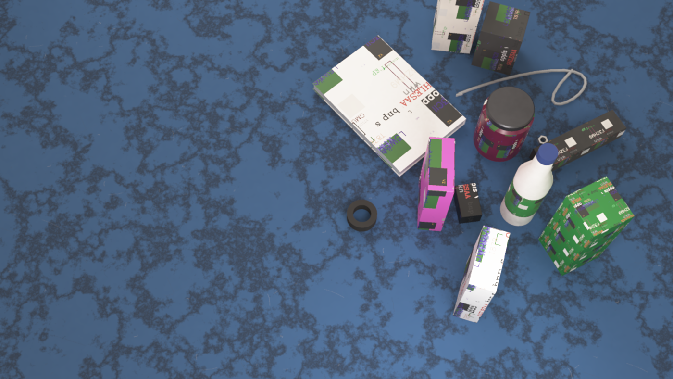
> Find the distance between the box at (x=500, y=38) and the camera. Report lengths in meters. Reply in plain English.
It's 1.5 m away.
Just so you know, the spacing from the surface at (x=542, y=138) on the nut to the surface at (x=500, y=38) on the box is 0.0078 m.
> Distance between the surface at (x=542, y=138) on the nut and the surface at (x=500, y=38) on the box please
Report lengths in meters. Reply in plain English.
About 0.2 m, going by the photo. Is 0.0078 m a typo?
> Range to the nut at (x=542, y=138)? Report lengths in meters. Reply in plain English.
It's 1.54 m away.
